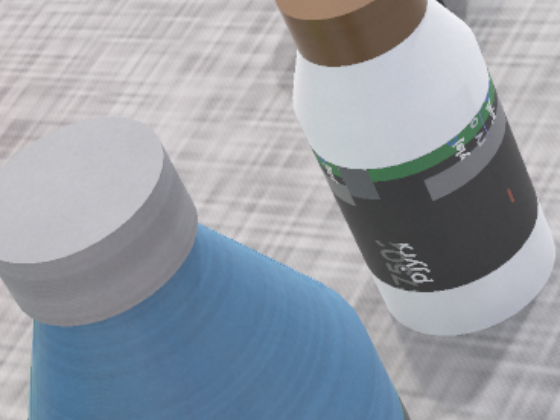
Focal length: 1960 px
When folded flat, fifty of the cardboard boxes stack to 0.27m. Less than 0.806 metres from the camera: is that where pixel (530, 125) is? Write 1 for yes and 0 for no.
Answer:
1
